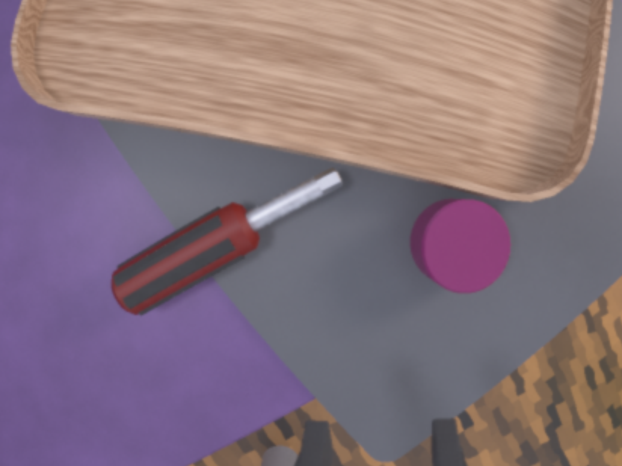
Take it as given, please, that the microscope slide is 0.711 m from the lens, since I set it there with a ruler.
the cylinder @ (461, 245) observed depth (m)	0.204
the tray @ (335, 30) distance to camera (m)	0.218
